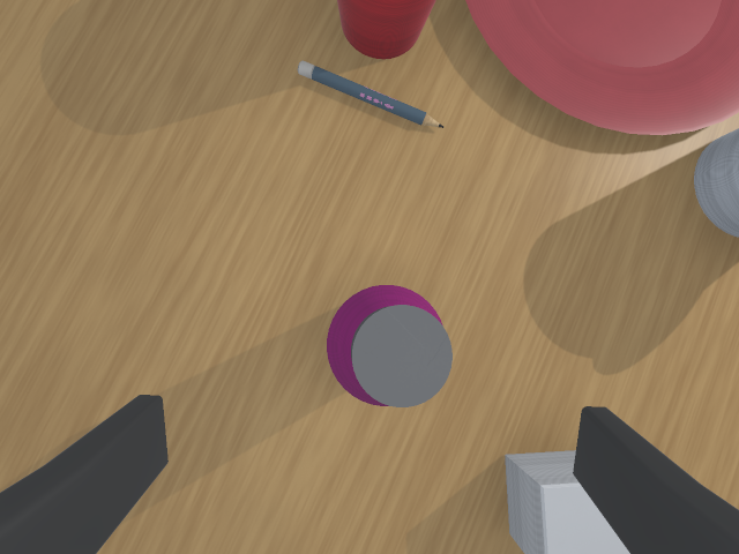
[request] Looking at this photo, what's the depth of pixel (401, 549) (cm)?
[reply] Around 24.1 centimeters
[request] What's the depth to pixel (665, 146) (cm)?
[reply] Around 27.7 centimeters
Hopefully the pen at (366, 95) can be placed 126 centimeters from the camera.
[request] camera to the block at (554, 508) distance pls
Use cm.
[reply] Around 20.3 centimeters
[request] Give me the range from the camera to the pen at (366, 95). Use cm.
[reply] Around 25.7 centimeters
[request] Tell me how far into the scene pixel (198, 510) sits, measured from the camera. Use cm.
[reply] Around 23.5 centimeters
